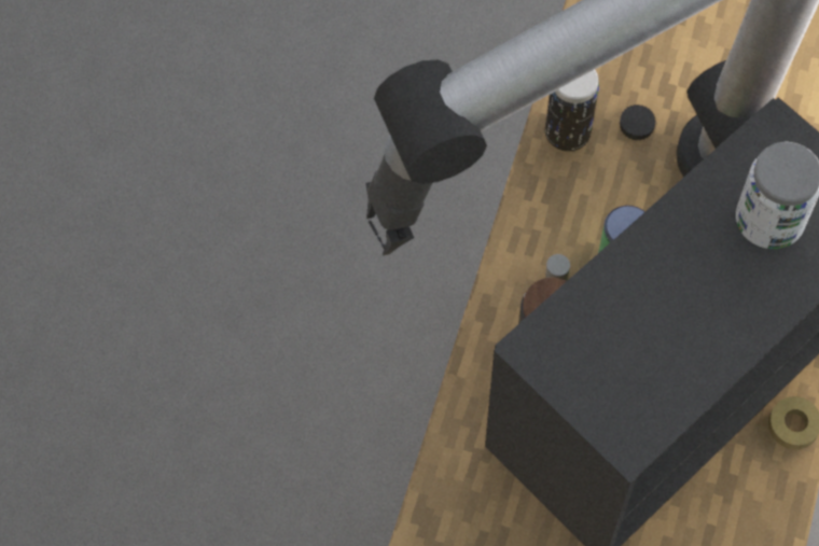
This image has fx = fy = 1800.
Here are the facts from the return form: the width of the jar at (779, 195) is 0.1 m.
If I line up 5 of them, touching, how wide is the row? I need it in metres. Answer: 0.5
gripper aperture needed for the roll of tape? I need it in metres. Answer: 0.08
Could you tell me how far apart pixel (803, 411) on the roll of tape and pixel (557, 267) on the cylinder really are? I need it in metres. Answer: 0.48
